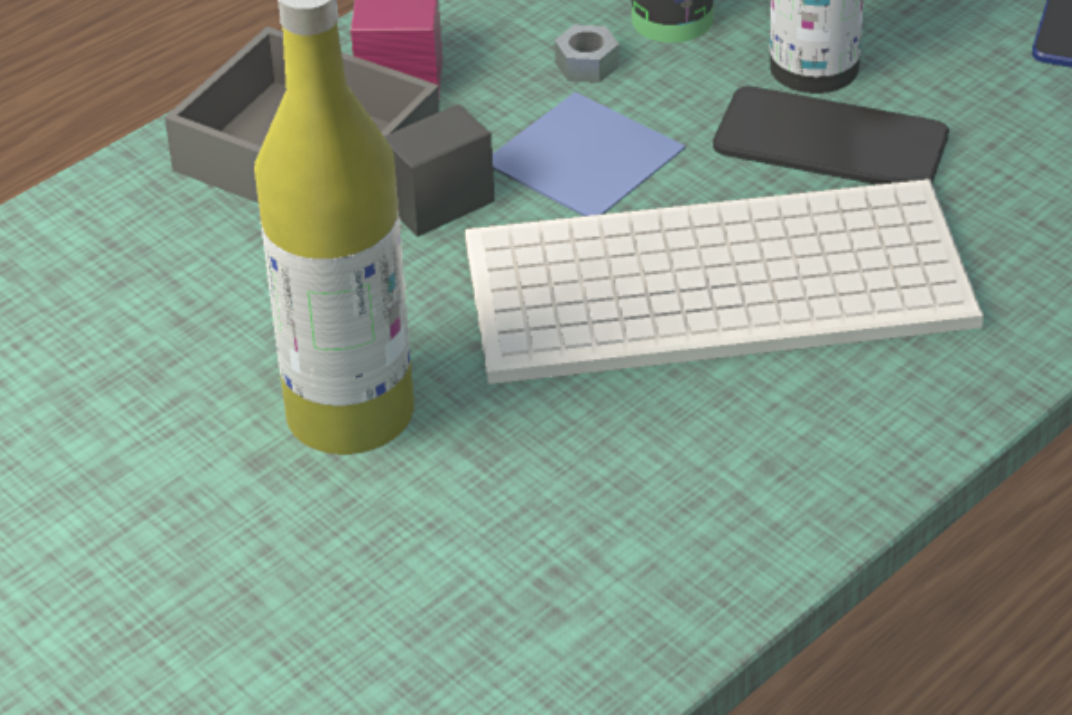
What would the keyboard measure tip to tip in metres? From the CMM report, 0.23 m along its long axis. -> 0.23 m.
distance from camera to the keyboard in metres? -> 1.21 m.
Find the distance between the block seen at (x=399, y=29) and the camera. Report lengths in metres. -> 1.32 m.
